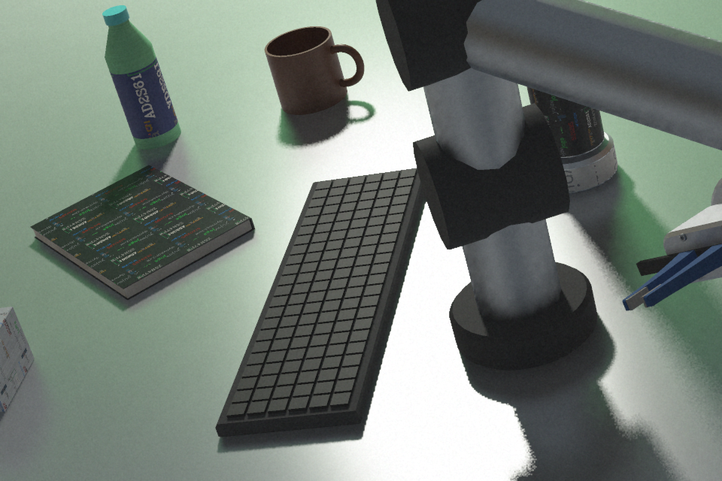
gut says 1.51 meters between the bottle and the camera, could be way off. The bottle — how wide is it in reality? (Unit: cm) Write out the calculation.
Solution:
Depth ≈ 194.0 cm
Endpoints: (114, 84), (159, 68)
Size in the image = sqrt((159 - 114)^2 + (84 - 68)^2) = 48 px
Focal length ≈ 1600 px
Physical size = depth * size in the image / focal length = 194.0 * 48 / 1600 = 5.8 cm
